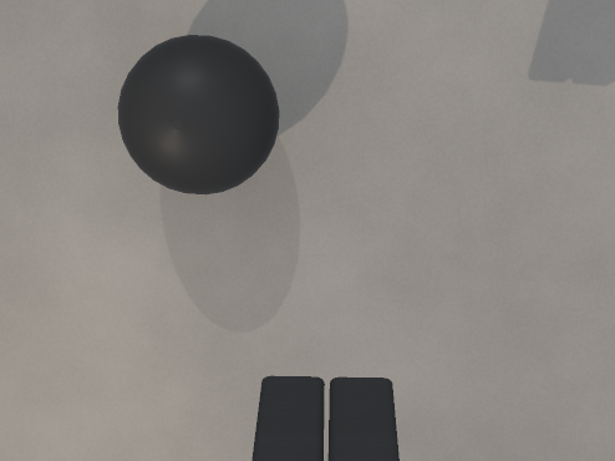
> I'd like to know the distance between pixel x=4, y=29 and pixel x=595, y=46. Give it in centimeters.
16.2 cm
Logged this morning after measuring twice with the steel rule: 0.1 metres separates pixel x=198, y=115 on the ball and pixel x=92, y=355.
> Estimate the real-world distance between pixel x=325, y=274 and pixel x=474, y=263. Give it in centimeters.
4.3 cm
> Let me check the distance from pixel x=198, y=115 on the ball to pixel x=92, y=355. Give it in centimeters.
10 cm
